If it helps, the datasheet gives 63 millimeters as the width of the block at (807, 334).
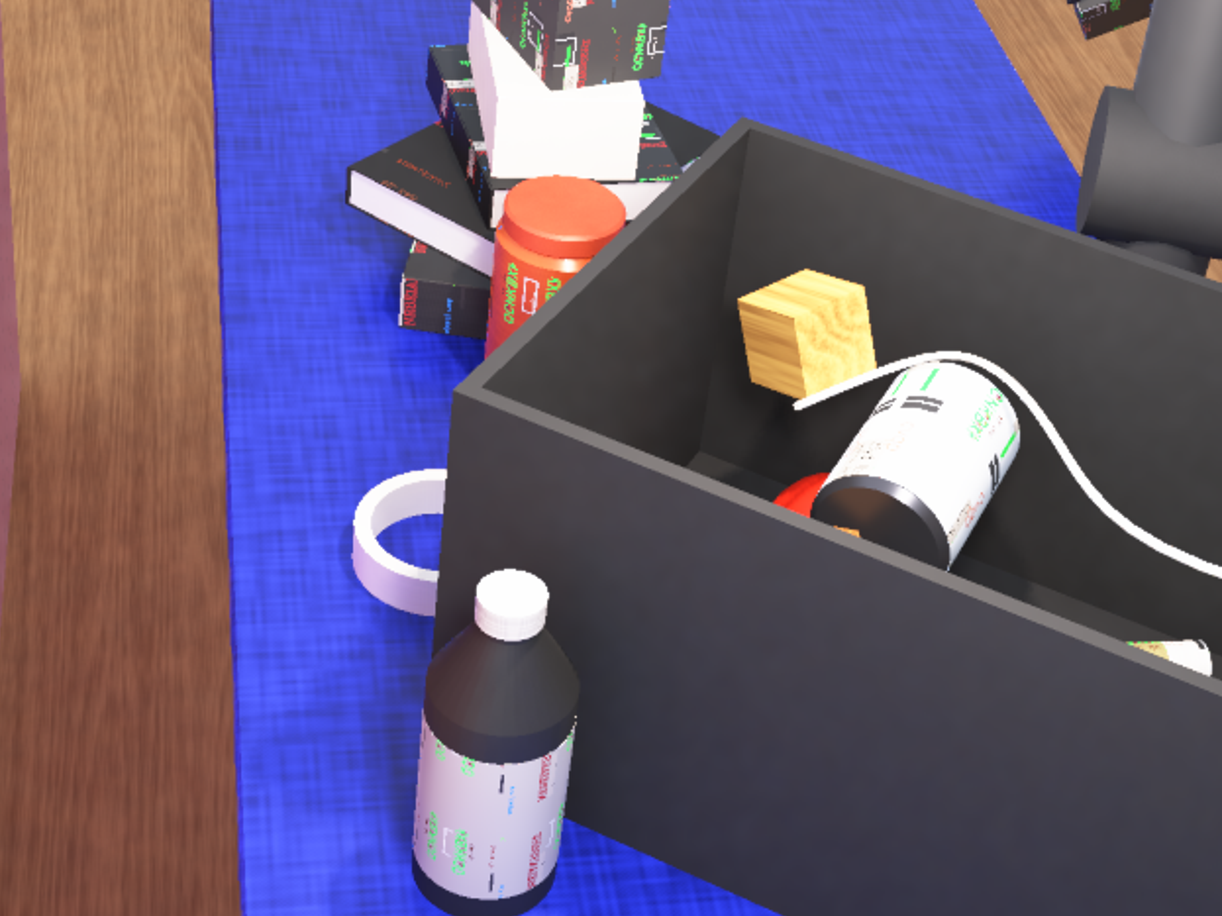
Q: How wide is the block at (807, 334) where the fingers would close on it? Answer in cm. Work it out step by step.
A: Real span = 6.3 cm, as given
So the width is 6.3 cm.
